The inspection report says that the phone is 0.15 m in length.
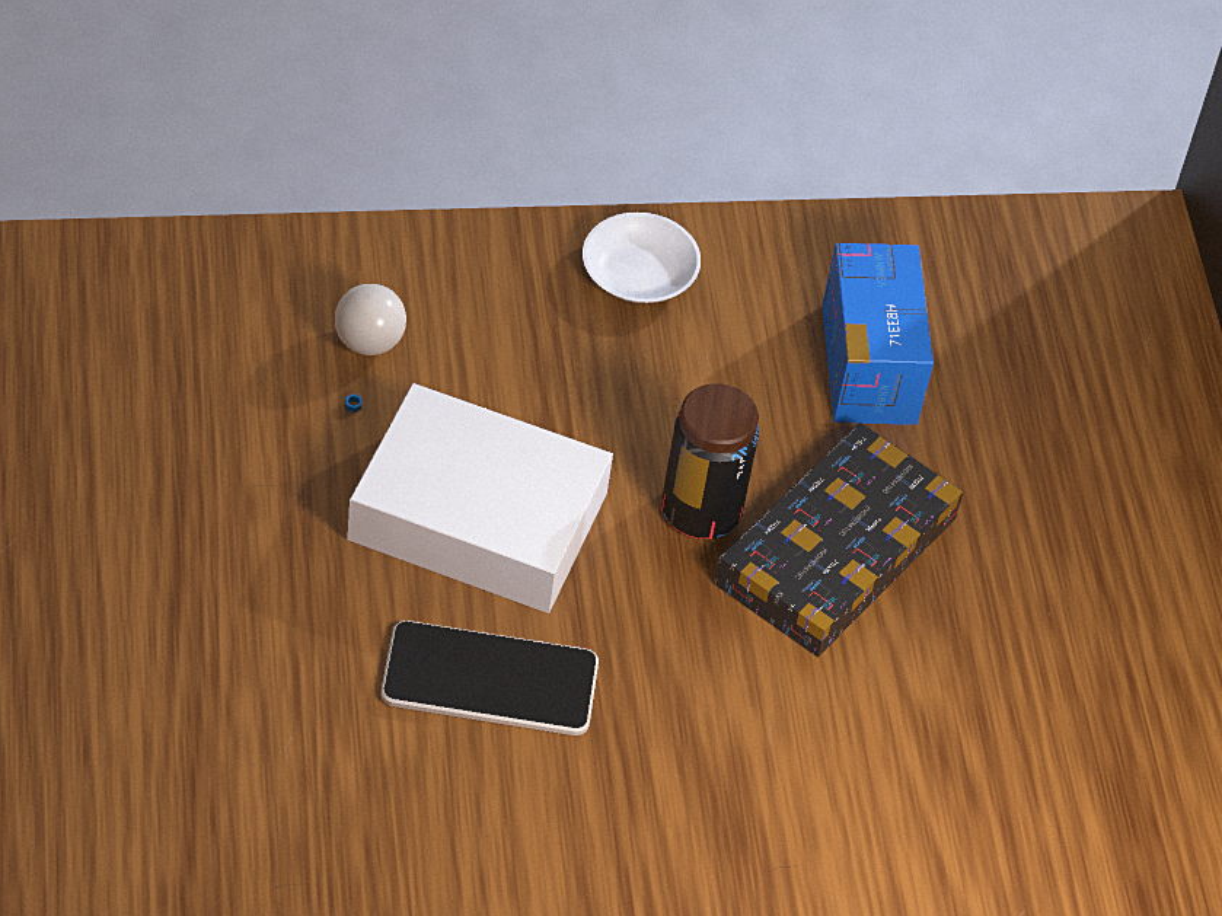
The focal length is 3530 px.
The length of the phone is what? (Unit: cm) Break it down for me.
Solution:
Actual span ≈ 15.0 cm (your figure)
No estimate is needed, so the answer is 15.0 cm.
